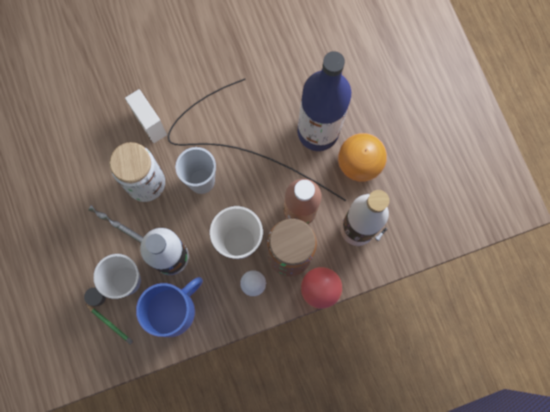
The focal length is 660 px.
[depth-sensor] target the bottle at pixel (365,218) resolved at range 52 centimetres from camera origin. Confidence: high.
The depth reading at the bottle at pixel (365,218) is 52 centimetres.
